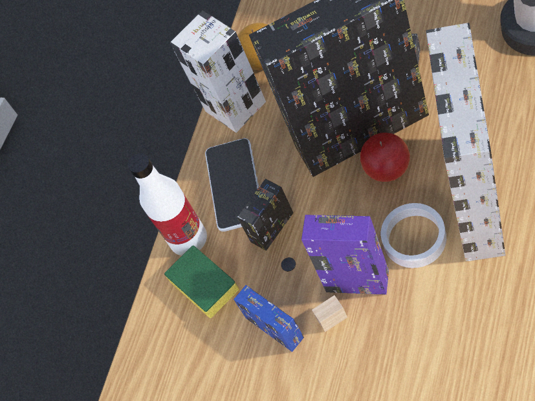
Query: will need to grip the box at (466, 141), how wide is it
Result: 0.06 meters
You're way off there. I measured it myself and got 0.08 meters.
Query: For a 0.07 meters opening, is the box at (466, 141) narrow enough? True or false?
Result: False
